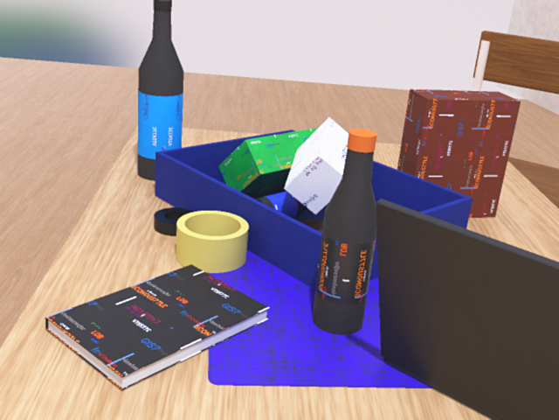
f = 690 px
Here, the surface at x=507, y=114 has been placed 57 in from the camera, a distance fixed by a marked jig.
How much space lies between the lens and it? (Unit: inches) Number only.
57
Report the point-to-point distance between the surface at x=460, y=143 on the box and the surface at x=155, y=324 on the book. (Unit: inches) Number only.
31
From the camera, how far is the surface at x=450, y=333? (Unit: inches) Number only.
33.6
